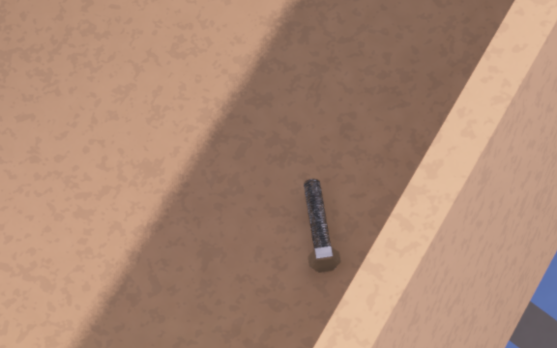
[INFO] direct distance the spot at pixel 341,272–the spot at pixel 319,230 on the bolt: 0.8 cm
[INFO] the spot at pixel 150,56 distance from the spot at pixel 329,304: 6.1 cm
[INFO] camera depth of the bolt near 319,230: 42.7 cm
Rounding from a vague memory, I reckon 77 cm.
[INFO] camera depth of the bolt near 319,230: 42.7 cm
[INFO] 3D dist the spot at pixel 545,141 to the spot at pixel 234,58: 8.1 cm
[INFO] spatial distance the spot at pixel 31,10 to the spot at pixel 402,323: 13.7 cm
